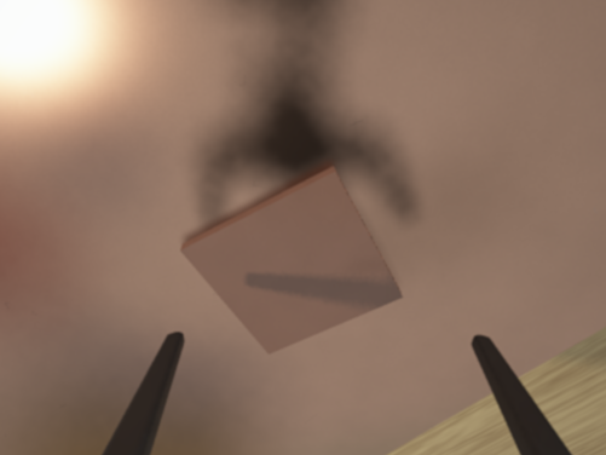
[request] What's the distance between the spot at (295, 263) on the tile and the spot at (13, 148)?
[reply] 91 mm
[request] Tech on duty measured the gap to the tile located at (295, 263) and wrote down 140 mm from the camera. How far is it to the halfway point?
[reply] 70 mm
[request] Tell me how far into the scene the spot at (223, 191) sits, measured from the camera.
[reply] 130 mm
